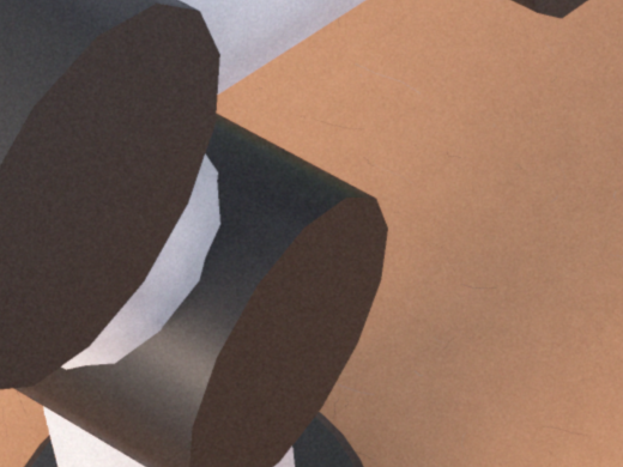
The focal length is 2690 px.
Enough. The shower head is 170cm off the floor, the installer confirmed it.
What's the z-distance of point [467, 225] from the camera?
Somewhere near 103.2cm.
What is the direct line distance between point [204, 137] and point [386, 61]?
About 43.3cm apart.
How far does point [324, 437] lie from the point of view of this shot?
Estimated at 94.2cm.
